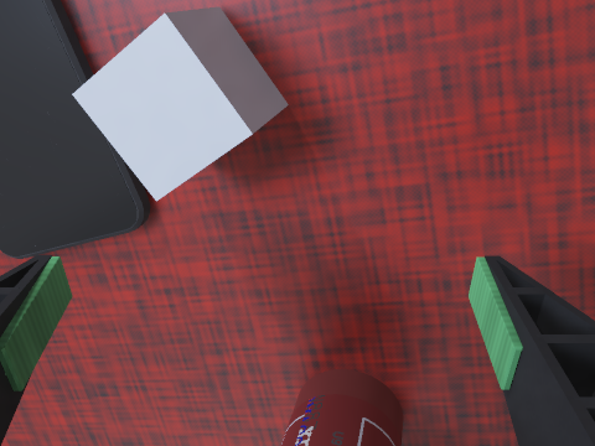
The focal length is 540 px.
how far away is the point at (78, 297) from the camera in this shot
About 0.245 m.
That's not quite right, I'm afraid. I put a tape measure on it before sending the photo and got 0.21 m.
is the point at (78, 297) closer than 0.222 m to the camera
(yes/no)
yes
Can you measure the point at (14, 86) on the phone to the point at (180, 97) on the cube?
It comes to 0.074 m.
